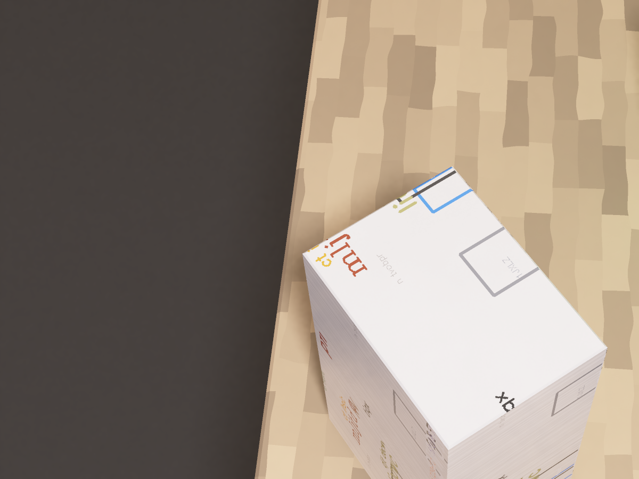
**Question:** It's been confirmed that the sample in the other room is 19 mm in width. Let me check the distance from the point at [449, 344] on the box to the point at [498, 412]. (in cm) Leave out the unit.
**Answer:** 3.1

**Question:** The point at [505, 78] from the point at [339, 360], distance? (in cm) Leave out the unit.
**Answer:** 25.6

